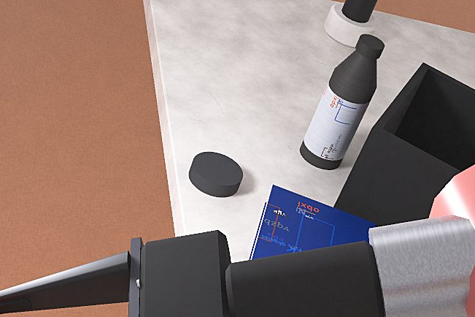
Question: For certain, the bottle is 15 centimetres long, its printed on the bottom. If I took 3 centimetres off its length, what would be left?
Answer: 12 centimetres

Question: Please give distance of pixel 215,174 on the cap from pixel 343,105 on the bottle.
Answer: 16 centimetres

